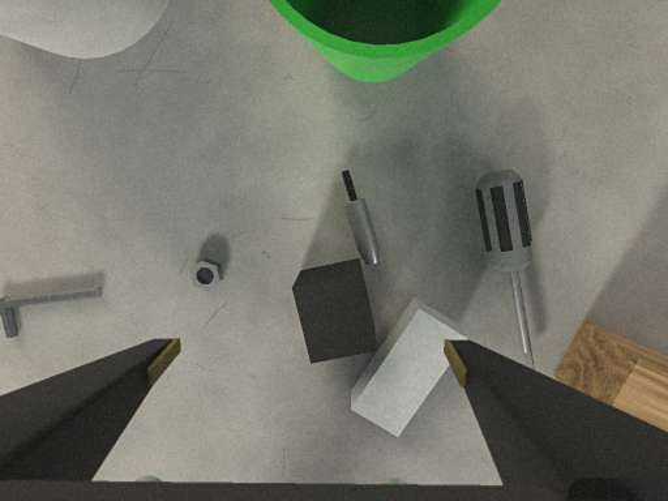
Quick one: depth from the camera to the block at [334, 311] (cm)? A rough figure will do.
Around 20 cm
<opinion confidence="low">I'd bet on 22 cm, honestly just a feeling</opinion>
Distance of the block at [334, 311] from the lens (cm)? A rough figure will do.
Around 20 cm
